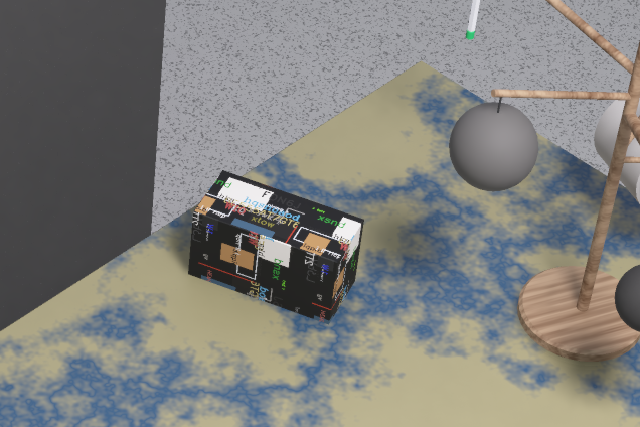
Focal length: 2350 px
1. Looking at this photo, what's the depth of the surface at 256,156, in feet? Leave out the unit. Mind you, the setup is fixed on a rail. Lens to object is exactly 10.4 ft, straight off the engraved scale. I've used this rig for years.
10.4
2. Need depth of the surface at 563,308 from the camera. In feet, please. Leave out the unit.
6.9
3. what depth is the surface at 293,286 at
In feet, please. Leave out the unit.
6.8
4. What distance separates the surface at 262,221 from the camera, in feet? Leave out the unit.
6.7
